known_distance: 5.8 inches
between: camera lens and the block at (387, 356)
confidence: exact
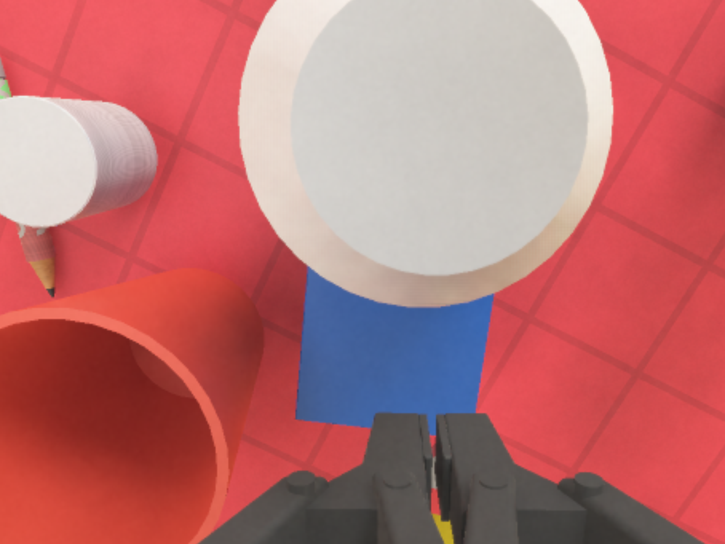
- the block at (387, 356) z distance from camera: 5.8 inches
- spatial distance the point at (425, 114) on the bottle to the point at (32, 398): 5.4 inches
